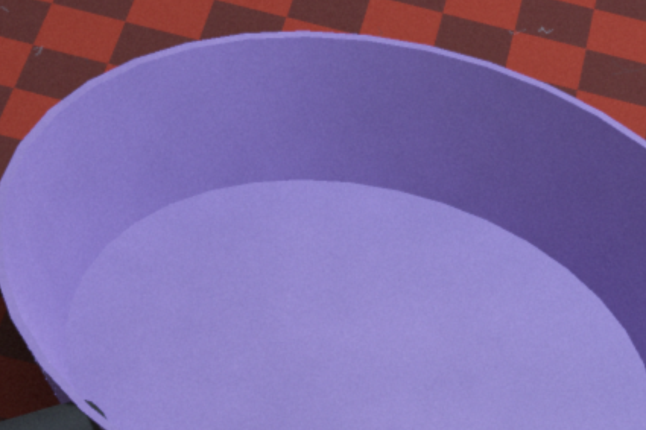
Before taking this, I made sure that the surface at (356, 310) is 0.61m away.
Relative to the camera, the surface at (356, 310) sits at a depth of 0.61m.
